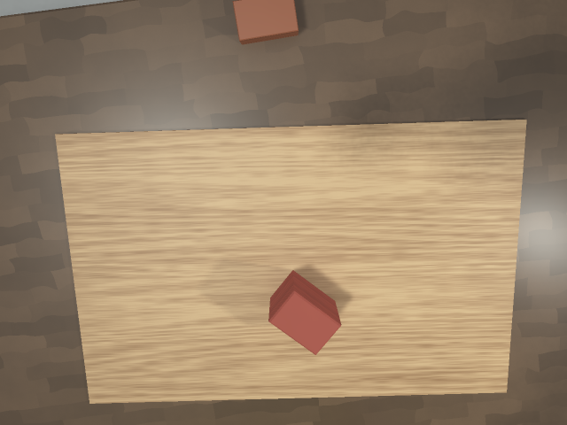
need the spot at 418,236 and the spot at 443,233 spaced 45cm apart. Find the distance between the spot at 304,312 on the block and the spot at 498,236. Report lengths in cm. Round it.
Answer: 19cm
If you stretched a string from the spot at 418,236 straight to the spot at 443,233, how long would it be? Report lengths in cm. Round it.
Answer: 2cm
